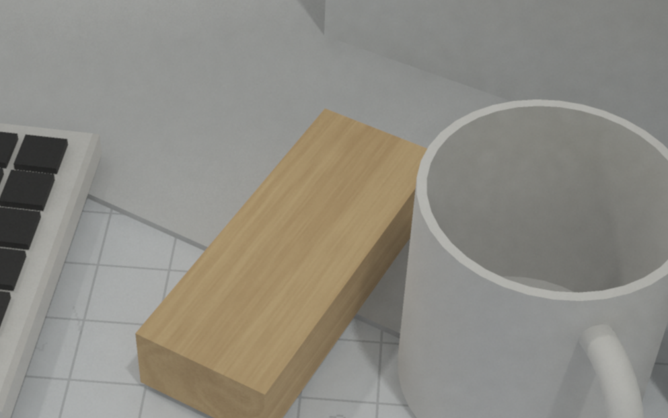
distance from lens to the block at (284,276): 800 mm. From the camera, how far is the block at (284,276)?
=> 800 mm.
